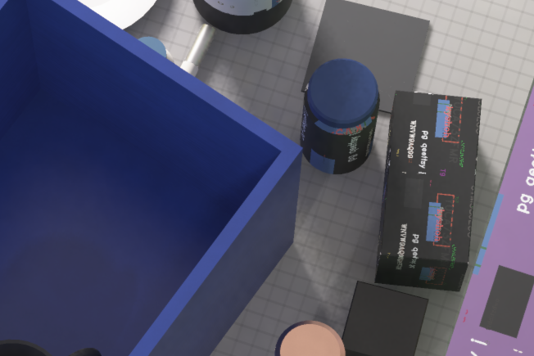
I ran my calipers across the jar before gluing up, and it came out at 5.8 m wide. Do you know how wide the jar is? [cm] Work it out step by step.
5.8 m can't be right, so I'll go by the picture.
Distance ≈ 199.4 cm
Endpoints: (303, 111), (376, 121)
Size in pixels = √((376 − 303)² + (121 − 111)²) = 74 px
Focal length ≈ 2530 px
Actual size = distance × size in pixels / focal length = 199.4 × 74 / 2530 = 5.8 cm
